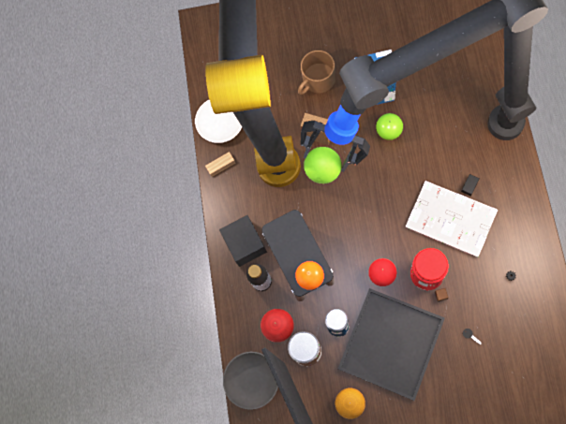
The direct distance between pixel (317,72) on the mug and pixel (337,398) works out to 2.9 ft.
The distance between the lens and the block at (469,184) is 6.4 ft.
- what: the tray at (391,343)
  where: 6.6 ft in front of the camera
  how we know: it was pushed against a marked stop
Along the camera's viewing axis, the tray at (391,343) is 6.6 ft out.
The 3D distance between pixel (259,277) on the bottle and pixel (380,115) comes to 2 ft.
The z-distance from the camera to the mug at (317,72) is 7.4 ft.
